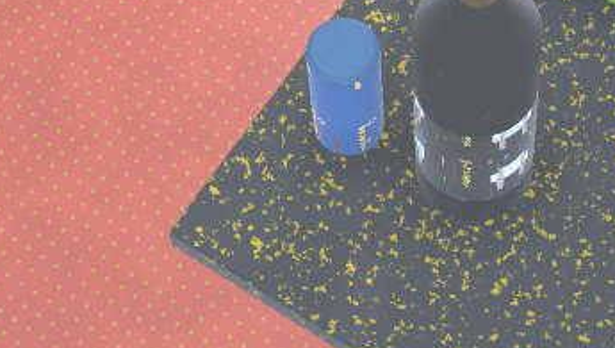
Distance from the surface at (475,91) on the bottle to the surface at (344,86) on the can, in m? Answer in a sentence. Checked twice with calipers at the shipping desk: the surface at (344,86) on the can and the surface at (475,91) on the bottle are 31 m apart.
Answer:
Roughly 0.15 m. The 31 m figure must have the wrong number or unit.
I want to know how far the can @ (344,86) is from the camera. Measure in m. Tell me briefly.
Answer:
Depth: 1.78 m.
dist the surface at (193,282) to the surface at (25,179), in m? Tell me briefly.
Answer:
Roughly 0.22 m in a straight line.
